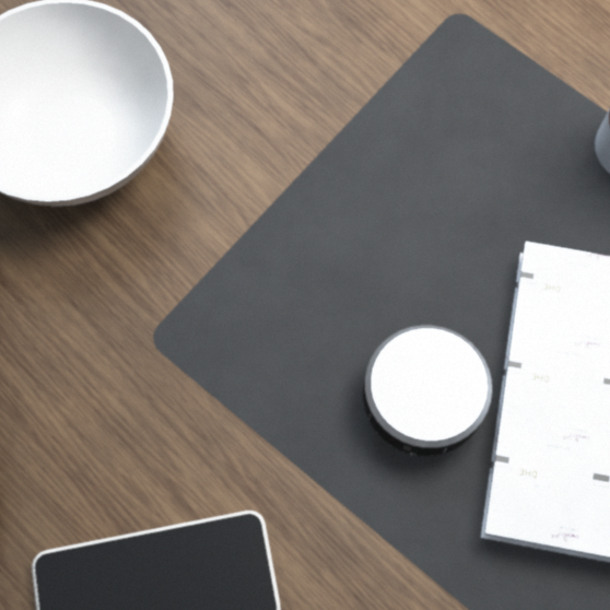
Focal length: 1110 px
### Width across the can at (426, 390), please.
8.5 cm

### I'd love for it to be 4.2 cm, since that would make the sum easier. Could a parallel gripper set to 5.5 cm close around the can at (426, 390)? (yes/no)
no

